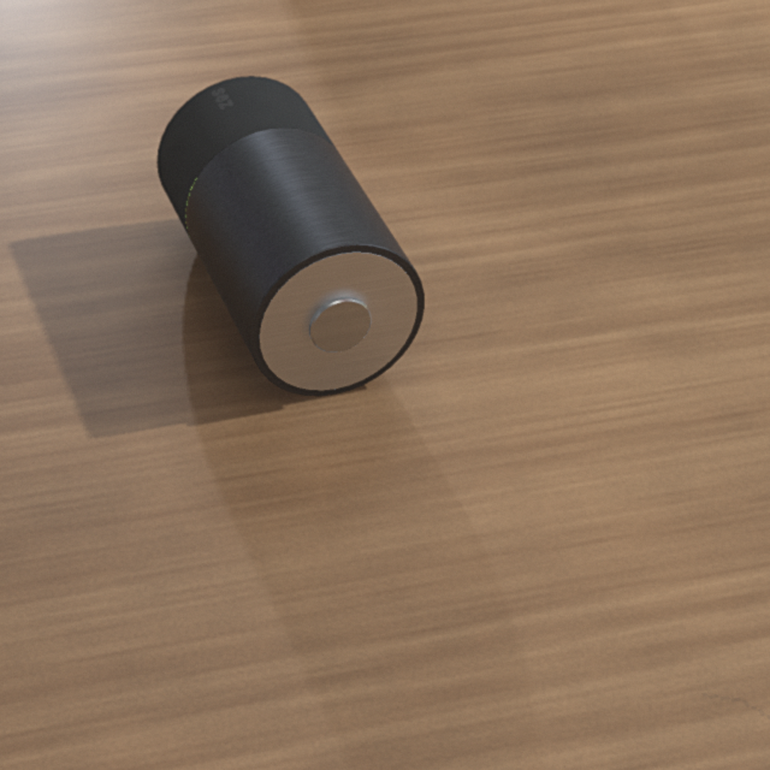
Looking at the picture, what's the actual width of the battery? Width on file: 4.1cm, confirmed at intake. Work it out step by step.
Physical span = 4.1 cm (from the question)
So the width is 4.1 cm.
